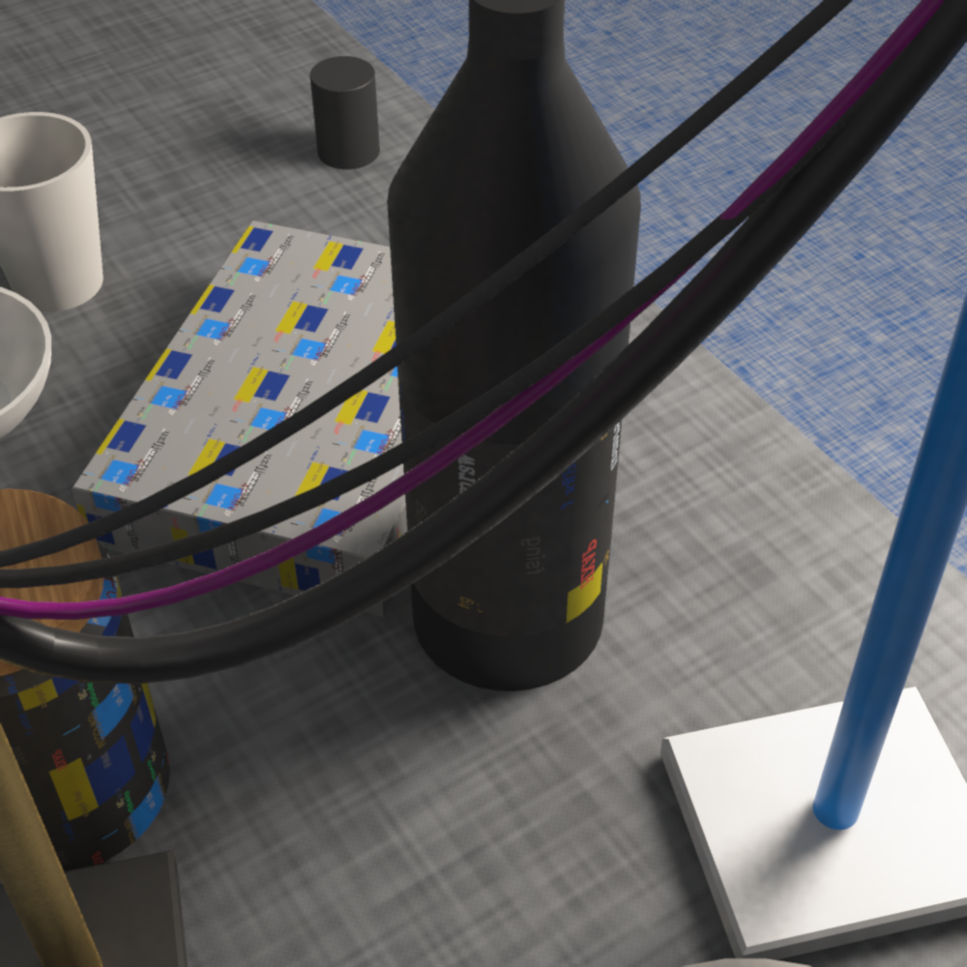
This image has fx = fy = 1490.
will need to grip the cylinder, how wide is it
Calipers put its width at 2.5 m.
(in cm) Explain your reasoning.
2.5 m can't be right, so I'll go by the picture.
Distance from the camera ≈ 90.3 cm
Edge pixels: (314, 115), (376, 110)
Size in pixels = sqrt((376 - 314)^2 + (115 - 110)^2) = 62 px
Real size = distance from the camera * size in pixels / focal length = 90.3 * 62 / 1490 = 3.8 cm
